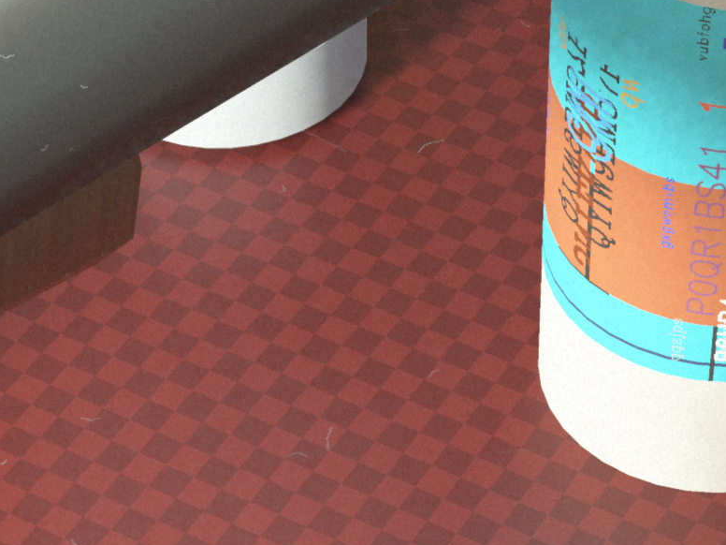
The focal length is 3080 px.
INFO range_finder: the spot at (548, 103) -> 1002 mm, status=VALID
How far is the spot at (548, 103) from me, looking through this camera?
1002 mm
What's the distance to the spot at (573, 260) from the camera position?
1011 mm
